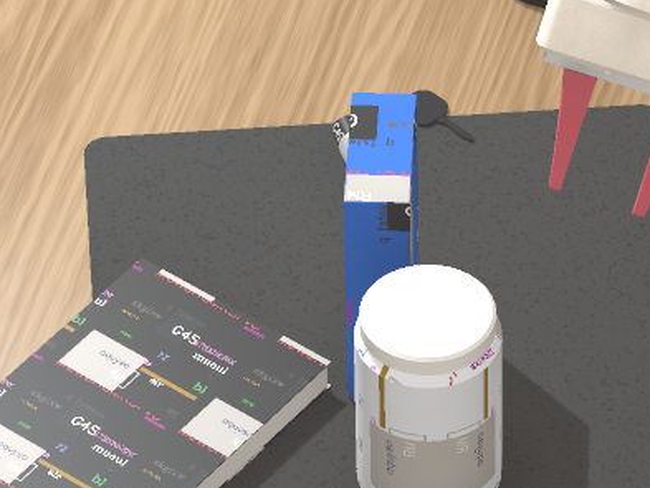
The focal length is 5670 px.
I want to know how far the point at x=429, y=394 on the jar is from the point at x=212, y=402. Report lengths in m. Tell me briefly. Straight line: 0.18 m.
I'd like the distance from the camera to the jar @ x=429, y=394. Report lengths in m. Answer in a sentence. That's 3.3 m.
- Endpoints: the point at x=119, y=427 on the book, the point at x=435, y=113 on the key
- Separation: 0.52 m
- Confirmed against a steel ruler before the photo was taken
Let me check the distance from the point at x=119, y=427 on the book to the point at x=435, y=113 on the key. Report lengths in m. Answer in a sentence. I get 0.52 m.
